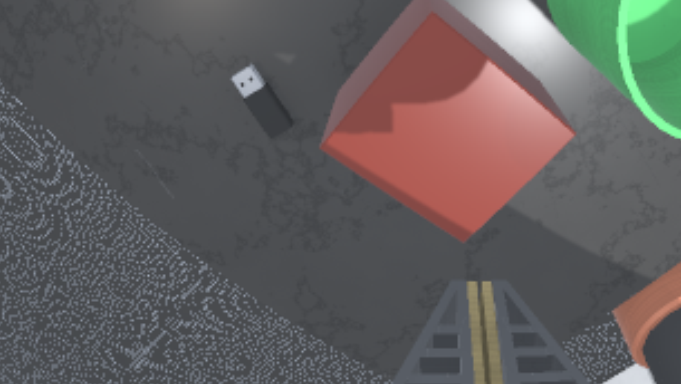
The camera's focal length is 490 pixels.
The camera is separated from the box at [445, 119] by 17.2 cm.
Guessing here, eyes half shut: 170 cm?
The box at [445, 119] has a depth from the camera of 17.2 cm.
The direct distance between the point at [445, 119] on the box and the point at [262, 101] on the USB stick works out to 10 cm.
